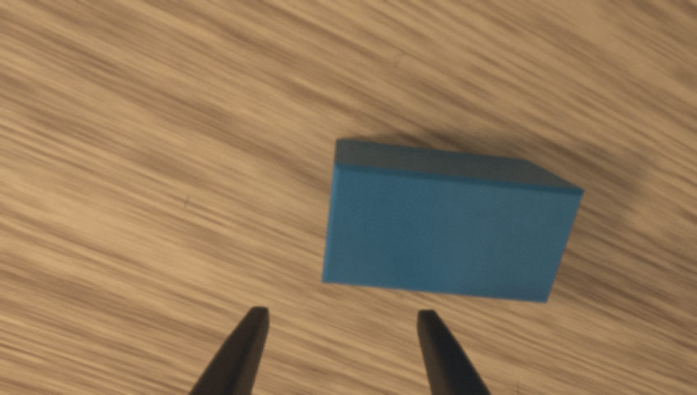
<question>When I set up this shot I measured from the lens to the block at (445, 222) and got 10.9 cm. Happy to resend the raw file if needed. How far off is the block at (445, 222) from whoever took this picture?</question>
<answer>10.9 cm from the camera.</answer>
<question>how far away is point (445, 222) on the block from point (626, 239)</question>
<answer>I get 9.9 cm.</answer>
